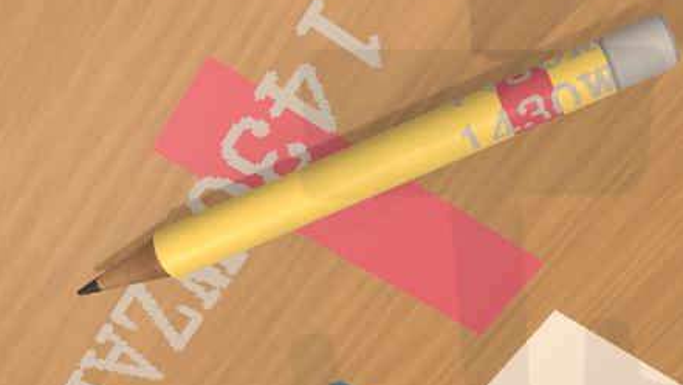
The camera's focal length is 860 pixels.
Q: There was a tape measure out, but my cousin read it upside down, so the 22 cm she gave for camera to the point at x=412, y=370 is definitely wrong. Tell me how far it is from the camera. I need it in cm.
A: 20.7 cm.
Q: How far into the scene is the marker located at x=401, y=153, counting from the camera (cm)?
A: 17 cm.
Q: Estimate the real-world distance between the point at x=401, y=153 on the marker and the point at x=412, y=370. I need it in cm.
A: 6.3 cm.
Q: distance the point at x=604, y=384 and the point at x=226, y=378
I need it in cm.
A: 9.2 cm.
